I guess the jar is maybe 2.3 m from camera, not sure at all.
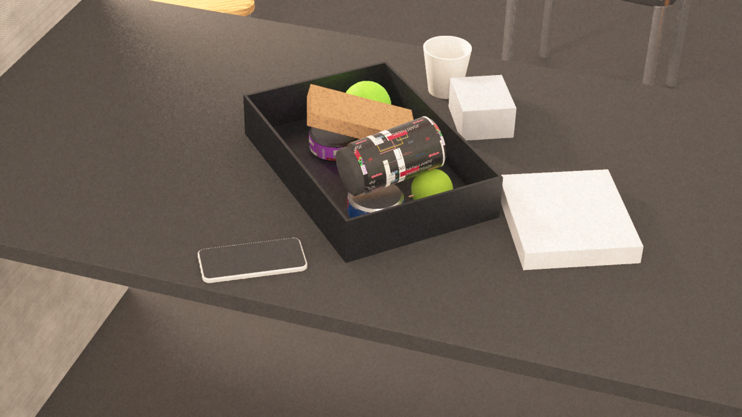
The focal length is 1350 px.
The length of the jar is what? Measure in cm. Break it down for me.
Depth ~ 199.8 cm
Edges: (339, 175), (442, 138)
Size in the image = sqrt((442 - 339)**2 + (175 - 138)**2) = 109 px
Actual size = depth * size in the image / focal length = 199.8 * 109 / 1350 = 16.1 cm
